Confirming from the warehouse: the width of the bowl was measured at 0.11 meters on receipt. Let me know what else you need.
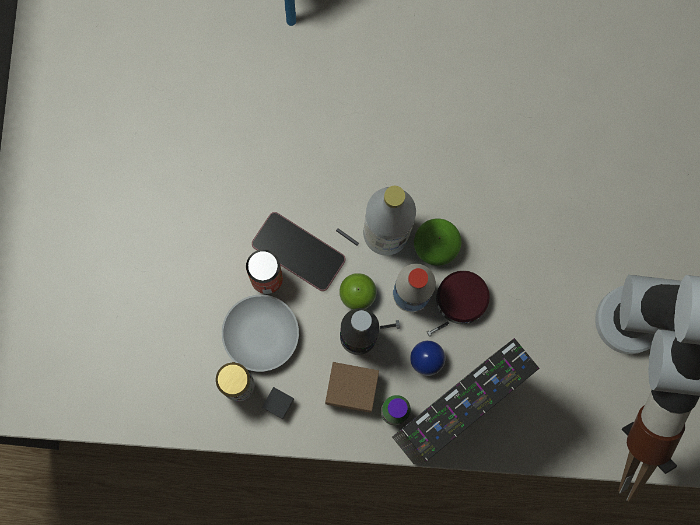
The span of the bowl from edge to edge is 0.11 meters.
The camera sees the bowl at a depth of 1.99 meters.
